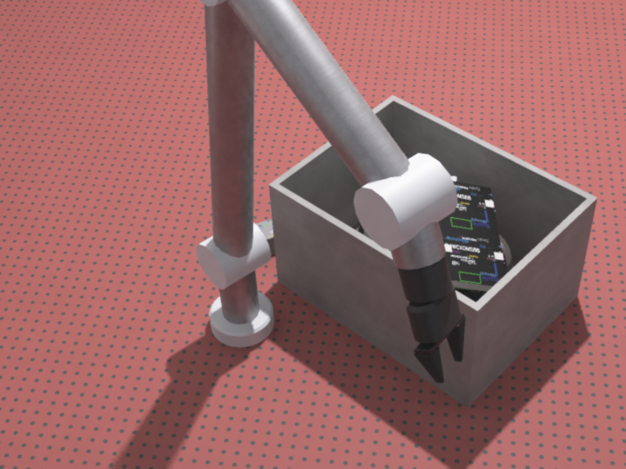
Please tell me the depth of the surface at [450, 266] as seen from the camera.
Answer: 157 cm
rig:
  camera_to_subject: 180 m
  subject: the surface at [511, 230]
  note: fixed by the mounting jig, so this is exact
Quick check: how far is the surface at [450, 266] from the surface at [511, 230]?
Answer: 23 cm
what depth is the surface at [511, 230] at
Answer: About 175 cm, going by the photo. Is 180 m a typo?
